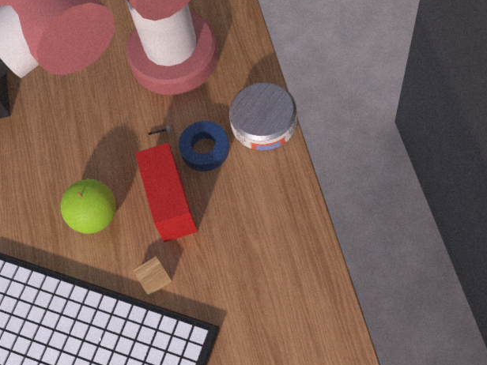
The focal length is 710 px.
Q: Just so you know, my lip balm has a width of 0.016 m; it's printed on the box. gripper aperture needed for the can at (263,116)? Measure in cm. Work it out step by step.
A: Depth ~ 89.0 cm
Endpoints: (229, 116), (296, 116)
Size in the image = 296 - 229 = 67 px
Real size = depth * size in the image / focal length = 89.0 * 67 / 710 = 8.4 cm
